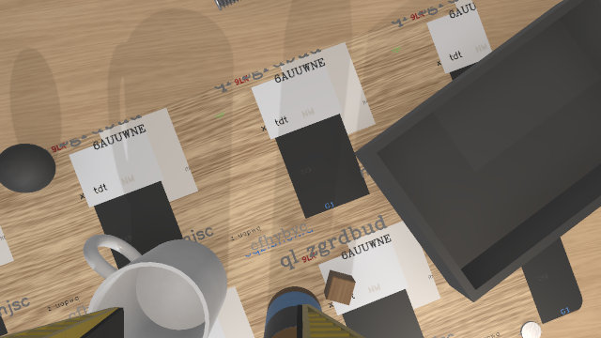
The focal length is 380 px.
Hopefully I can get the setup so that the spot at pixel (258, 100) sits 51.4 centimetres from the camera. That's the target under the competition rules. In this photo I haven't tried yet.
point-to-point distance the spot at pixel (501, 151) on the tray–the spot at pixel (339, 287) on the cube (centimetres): 20.2
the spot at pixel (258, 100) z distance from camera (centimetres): 35.4
